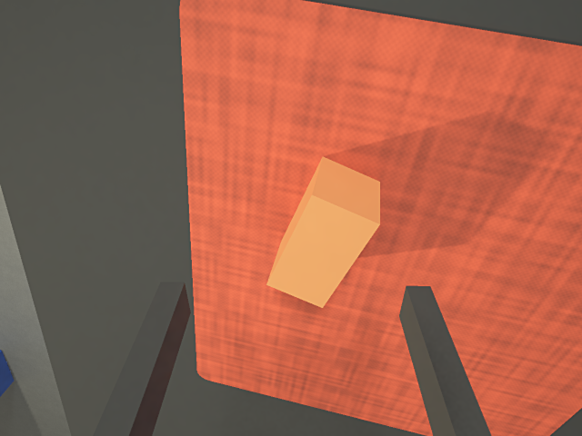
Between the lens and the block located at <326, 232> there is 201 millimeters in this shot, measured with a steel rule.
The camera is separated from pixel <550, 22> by 167 millimeters.
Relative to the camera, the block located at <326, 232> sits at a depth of 201 millimeters.
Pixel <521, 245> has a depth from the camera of 233 millimeters.
